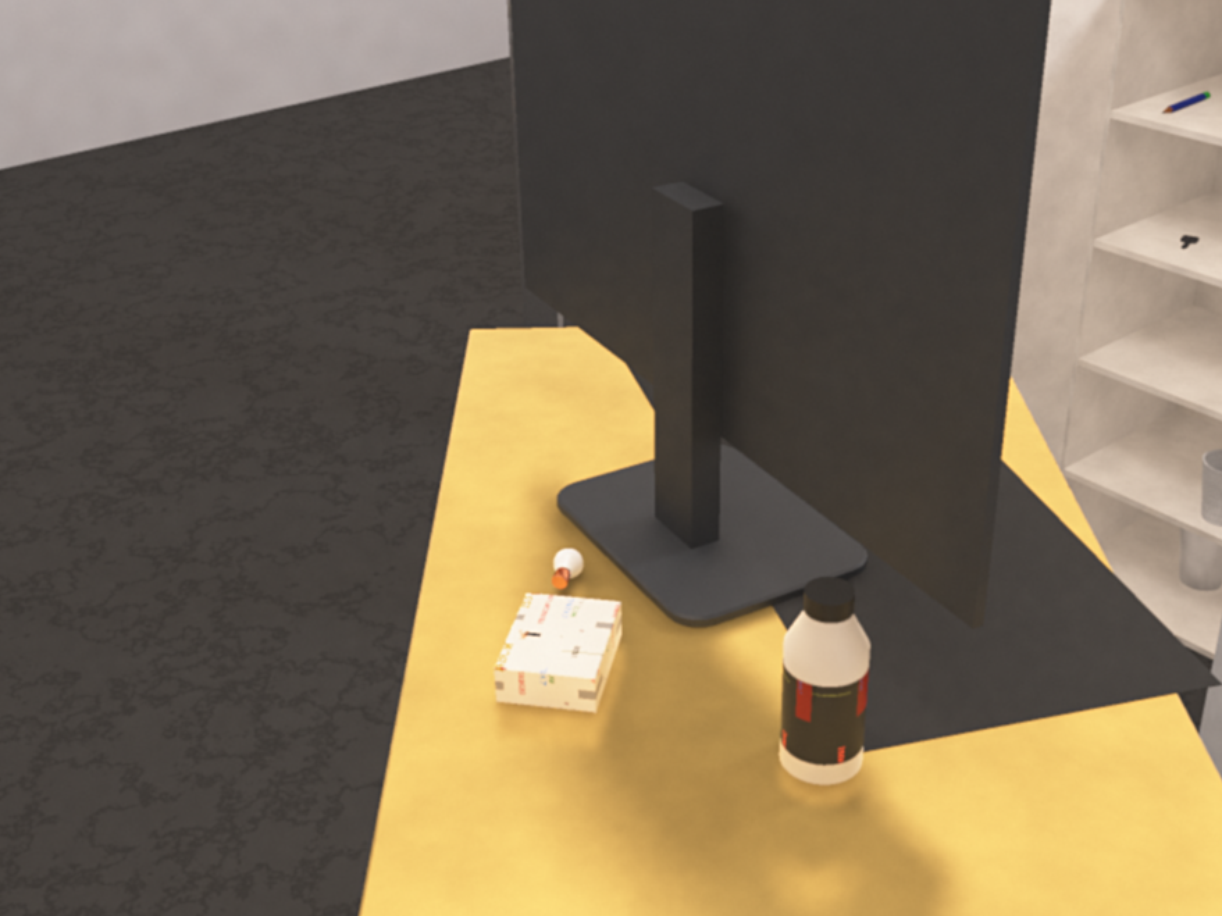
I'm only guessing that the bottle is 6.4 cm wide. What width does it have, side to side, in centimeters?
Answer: 4.9 cm.
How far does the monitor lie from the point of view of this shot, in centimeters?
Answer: 100.8 cm.
